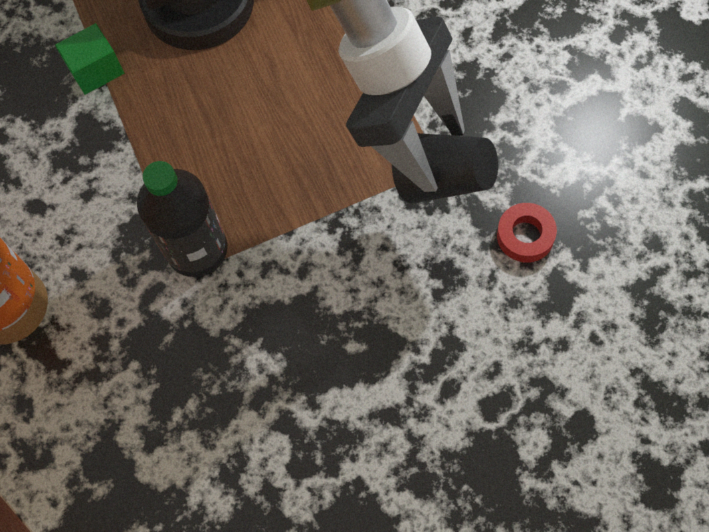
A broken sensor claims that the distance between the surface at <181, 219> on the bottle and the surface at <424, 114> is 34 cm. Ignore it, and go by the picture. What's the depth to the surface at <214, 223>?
Approximately 102.3 cm
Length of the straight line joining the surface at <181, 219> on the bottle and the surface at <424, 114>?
Approximately 33 cm
